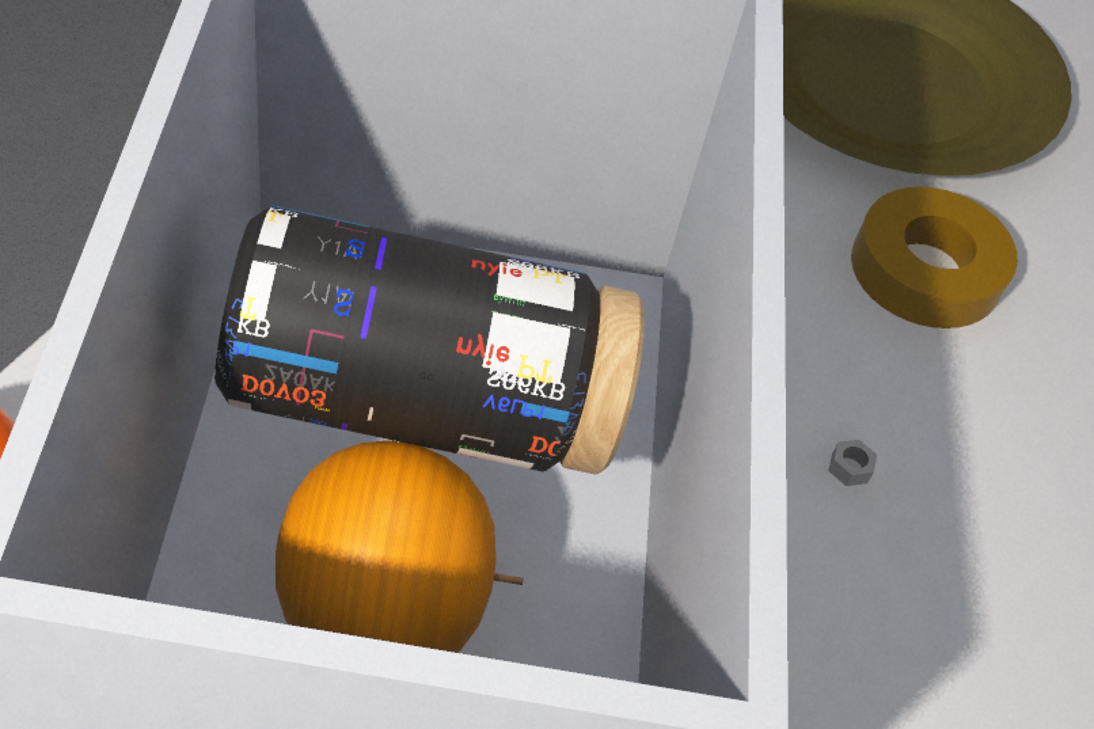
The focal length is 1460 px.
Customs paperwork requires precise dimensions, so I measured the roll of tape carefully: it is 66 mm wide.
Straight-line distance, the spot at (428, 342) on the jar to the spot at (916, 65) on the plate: 400 mm.
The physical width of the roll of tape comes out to 66 mm.
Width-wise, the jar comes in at 67 mm.
